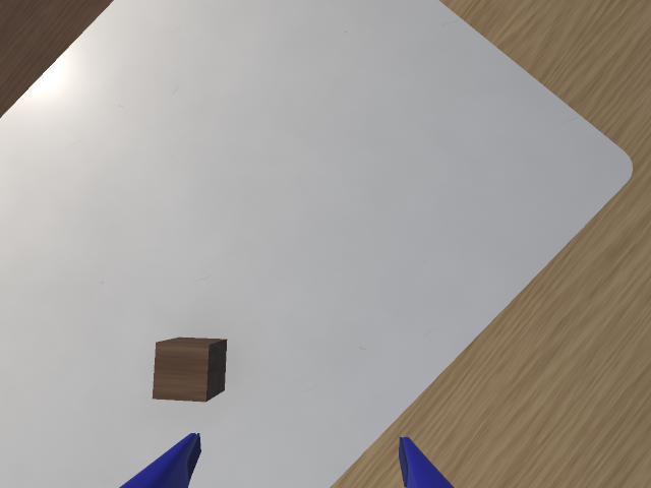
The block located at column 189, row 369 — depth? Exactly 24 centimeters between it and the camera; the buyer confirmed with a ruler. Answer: 24 centimeters
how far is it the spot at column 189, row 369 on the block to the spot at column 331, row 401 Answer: 7.8 centimeters
